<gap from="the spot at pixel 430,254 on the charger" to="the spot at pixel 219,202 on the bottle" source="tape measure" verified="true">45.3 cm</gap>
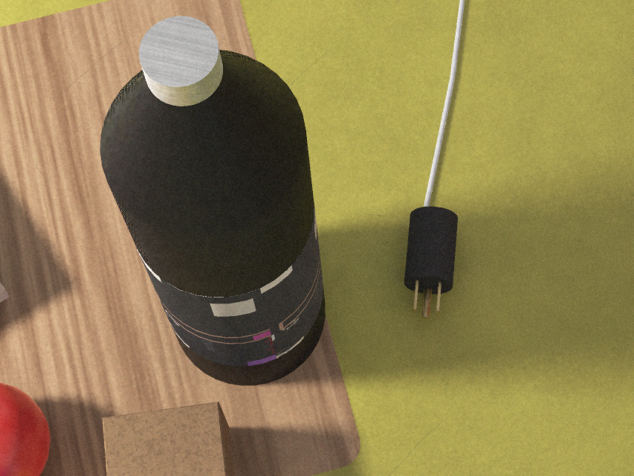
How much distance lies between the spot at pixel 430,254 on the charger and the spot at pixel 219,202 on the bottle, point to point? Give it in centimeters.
45.3 cm

